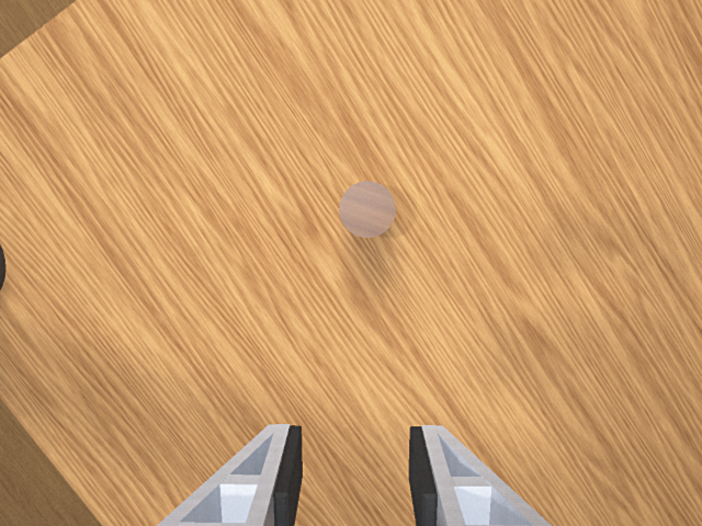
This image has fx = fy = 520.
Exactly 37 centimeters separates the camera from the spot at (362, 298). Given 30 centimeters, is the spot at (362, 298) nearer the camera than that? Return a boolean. false
